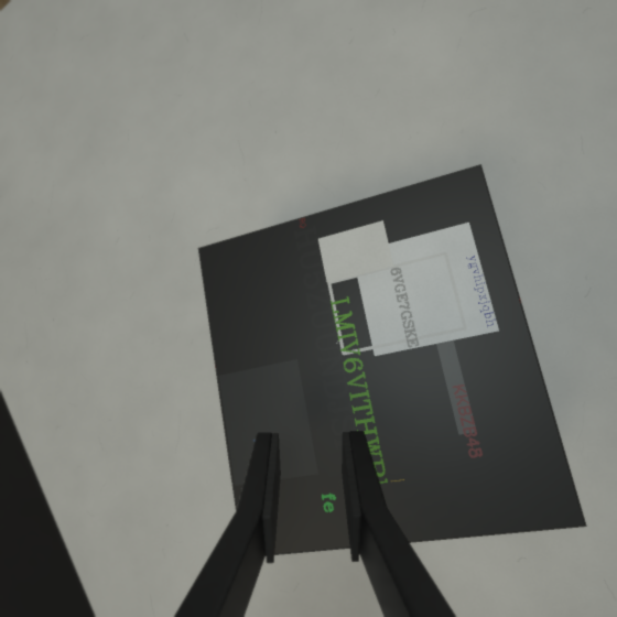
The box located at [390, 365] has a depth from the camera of 16 cm.
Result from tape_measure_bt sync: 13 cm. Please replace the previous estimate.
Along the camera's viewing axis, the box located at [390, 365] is 13 cm out.
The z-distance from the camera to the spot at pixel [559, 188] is 17 cm.
